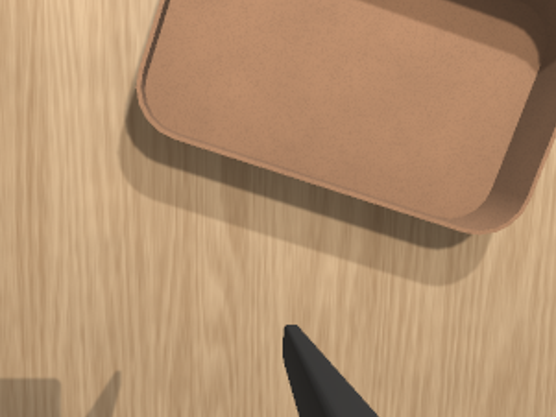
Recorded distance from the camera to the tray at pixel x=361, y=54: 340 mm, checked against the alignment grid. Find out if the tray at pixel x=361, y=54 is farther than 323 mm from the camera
Yes.
